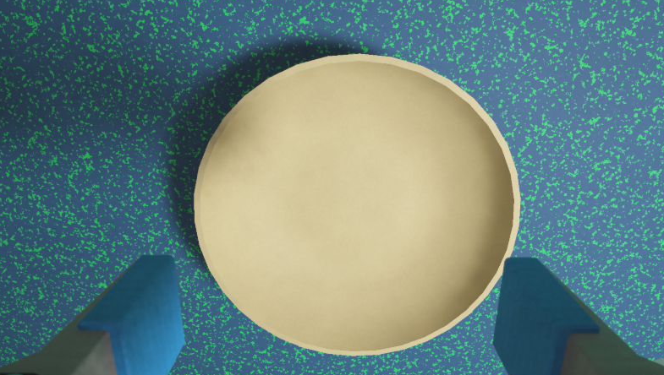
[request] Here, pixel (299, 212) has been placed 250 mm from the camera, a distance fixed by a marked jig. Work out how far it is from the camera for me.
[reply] 250 mm
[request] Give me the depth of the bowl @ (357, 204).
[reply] 247 mm
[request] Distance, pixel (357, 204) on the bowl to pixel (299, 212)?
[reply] 34 mm
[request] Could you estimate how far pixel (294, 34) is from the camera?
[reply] 222 mm
